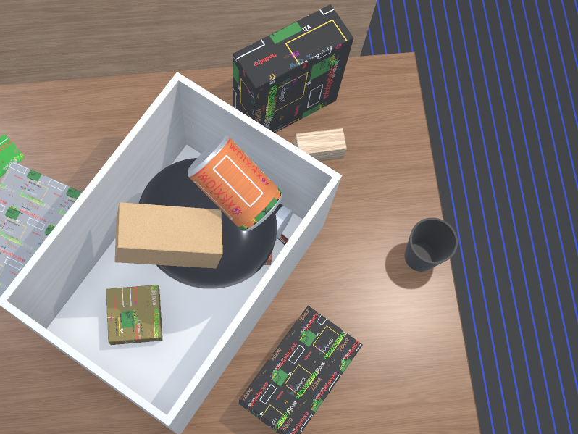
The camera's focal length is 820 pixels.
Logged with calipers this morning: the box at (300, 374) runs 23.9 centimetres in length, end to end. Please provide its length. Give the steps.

True size = 23.9 cm (from the question)
No estimate is needed, so the answer is 23.9 cm.
